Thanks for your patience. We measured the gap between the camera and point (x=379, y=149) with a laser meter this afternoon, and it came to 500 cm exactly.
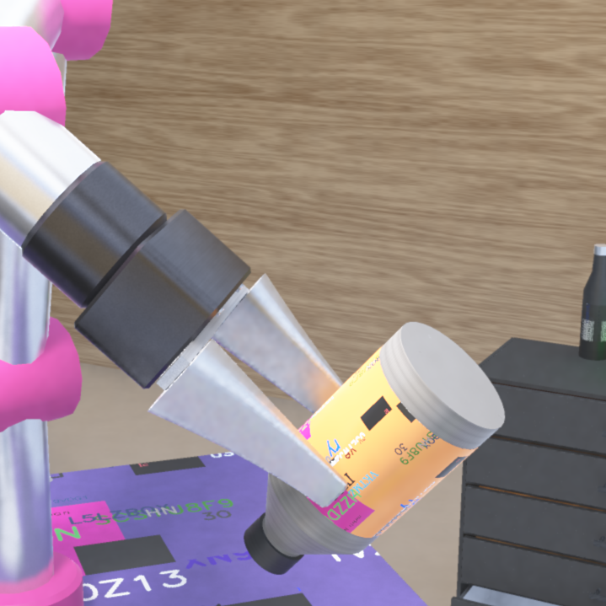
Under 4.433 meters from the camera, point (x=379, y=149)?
no

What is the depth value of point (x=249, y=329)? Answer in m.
roughly 0.885 meters

